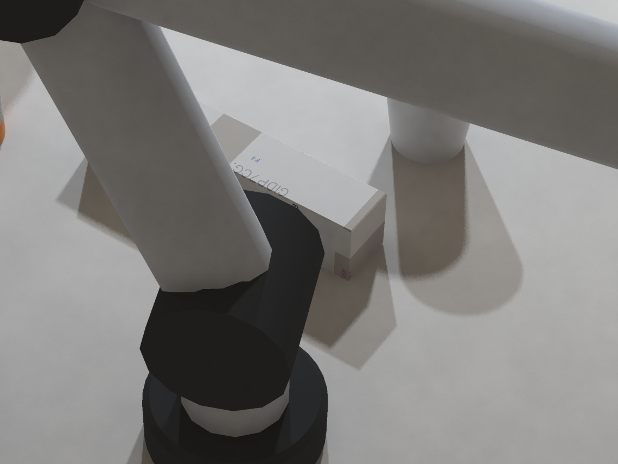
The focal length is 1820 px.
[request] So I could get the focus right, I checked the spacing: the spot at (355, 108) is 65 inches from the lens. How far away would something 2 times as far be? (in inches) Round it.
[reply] 130 inches
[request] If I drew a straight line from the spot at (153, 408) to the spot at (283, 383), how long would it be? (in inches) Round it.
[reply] 6 inches
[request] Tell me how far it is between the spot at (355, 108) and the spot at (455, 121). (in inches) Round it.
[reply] 5 inches
